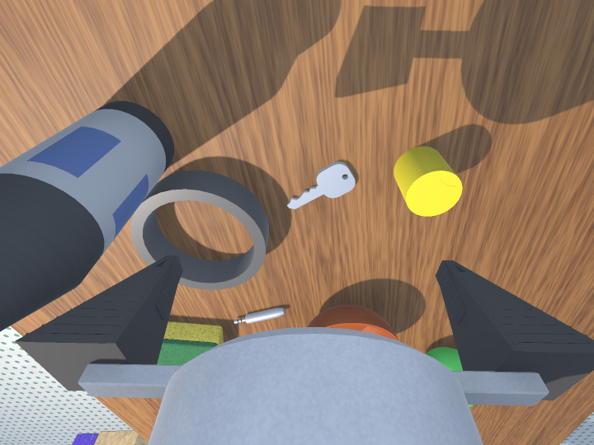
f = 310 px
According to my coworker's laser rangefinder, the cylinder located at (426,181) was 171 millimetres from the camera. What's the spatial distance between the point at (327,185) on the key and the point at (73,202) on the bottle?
138 millimetres.

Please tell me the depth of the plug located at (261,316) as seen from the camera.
290 millimetres.

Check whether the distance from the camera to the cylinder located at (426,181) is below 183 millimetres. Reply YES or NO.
YES.

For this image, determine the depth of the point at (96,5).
152 millimetres.

